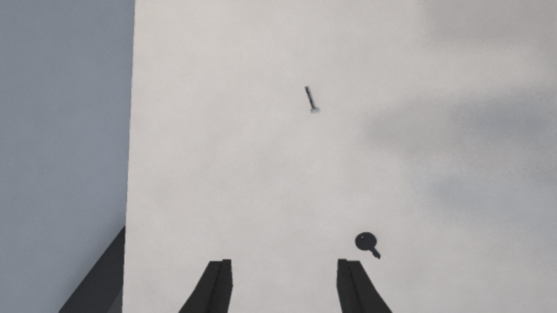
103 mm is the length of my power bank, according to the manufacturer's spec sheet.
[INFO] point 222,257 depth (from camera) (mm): 393
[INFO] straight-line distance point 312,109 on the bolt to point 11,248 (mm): 773
